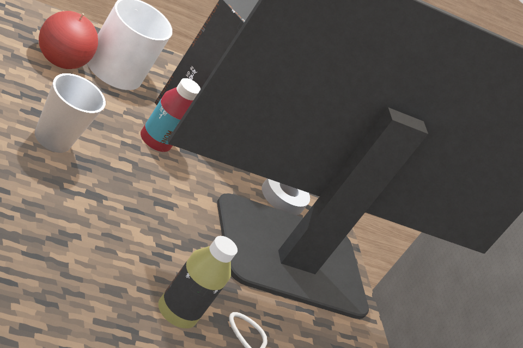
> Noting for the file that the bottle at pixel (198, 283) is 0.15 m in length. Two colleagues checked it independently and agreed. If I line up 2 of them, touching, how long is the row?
That comes to 0.3 m.
